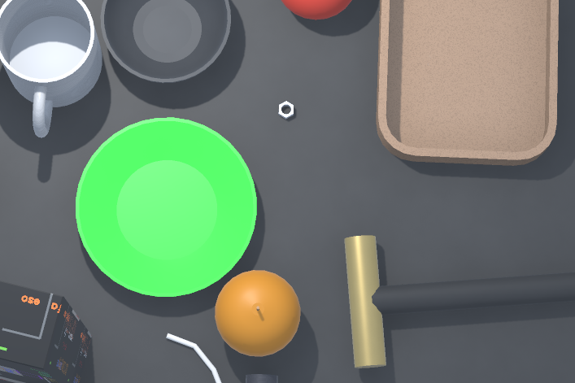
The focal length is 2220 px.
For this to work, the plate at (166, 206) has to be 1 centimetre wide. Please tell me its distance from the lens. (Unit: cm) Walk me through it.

Actual span ≈ 15.4 cm
Edge pixels: (76, 207), (256, 207)
Span in pixels = 256 − 76 = 180 px
Depth = focal length × actual span ÷ span in pixels = 2220 × 15.4 ÷ 180 = 189.9 cm
